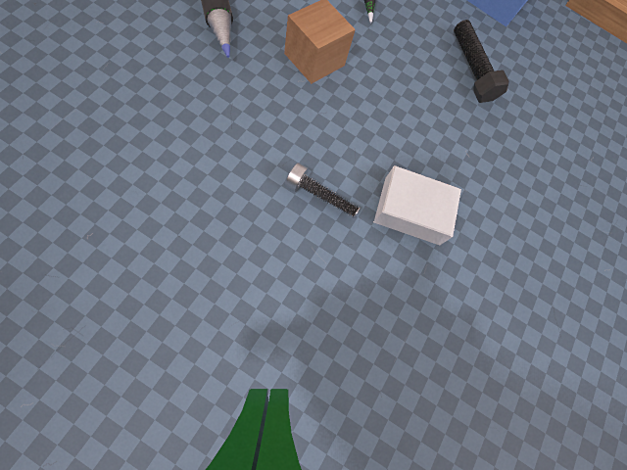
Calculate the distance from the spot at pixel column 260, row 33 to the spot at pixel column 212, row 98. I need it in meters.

Just about 0.061m.

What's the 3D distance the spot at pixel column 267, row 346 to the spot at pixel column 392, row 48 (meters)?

approx 0.214m

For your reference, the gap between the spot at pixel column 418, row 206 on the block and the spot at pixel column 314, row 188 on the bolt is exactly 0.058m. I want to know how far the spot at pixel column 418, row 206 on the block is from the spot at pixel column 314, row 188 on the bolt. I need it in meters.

I get 0.058m.

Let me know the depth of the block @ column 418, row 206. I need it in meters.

The depth is 0.207m.

